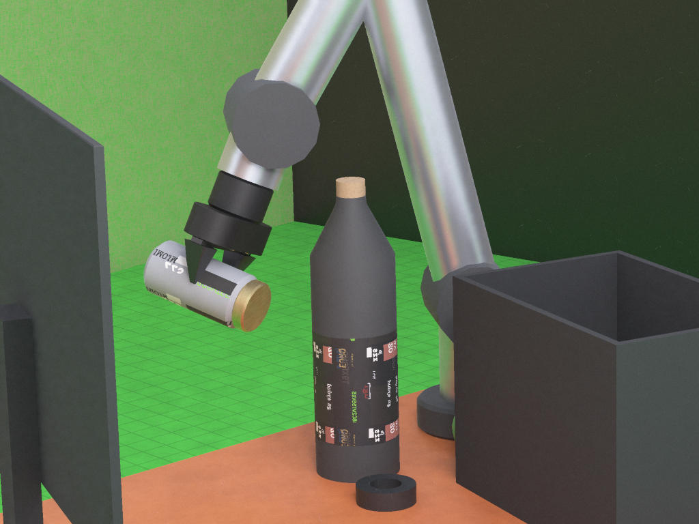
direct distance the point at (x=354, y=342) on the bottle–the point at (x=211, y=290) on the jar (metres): 0.19
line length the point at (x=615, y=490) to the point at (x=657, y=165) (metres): 3.46
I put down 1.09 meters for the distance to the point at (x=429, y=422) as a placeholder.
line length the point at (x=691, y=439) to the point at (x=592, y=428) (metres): 0.09
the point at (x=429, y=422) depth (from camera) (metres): 2.6
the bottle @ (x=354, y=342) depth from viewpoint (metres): 2.43
